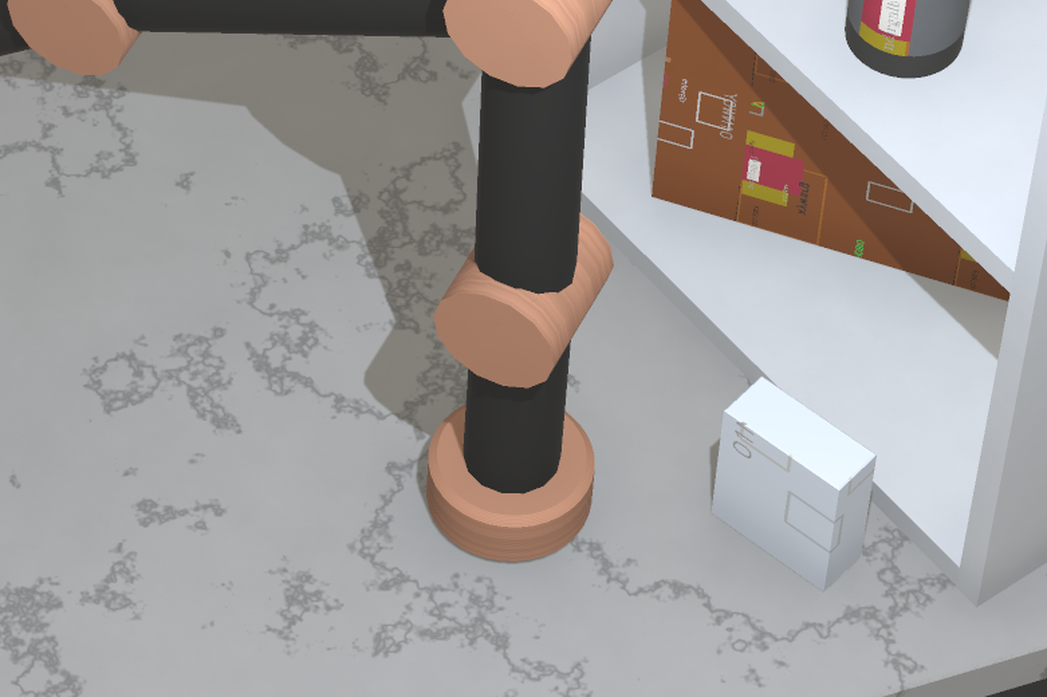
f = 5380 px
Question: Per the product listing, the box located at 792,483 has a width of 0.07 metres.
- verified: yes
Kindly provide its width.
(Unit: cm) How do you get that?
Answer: True span = 7.0 cm, as given
There's nothing to calculate: the width is 7.0 cm.
